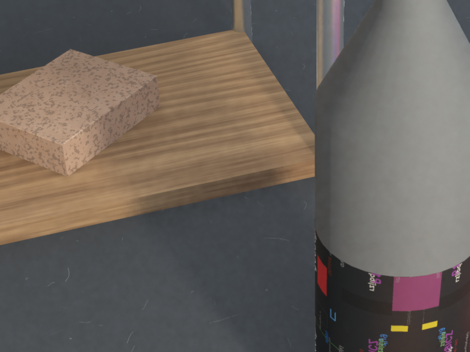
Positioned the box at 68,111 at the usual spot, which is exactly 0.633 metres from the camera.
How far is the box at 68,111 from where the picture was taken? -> 0.633 metres
